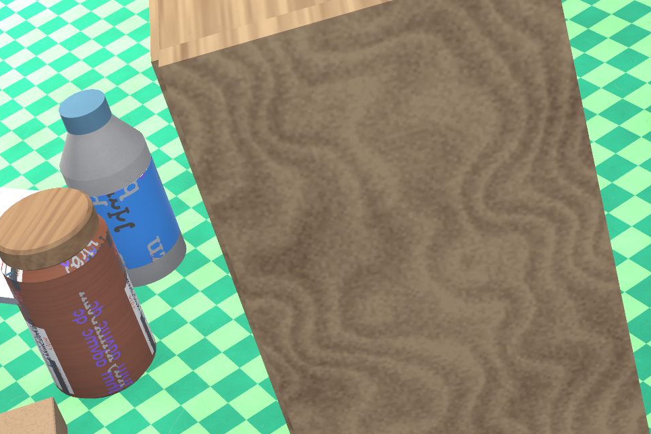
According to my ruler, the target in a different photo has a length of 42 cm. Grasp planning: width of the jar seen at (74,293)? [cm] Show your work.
Depth ≈ 104.3 cm
Edges: (23, 317), (125, 269)
Span in pixels = √((125 - 23)² + (317 - 269)²) = 113 px
Focal length ≈ 1790 px
True span = depth × span in pixels / focal length = 104.3 × 113 / 1790 = 6.6 cm
